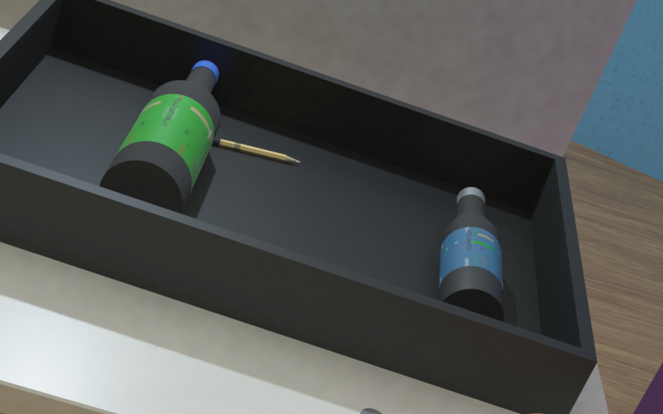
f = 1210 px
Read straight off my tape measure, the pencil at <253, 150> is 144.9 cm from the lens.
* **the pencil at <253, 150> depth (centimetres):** 144.9
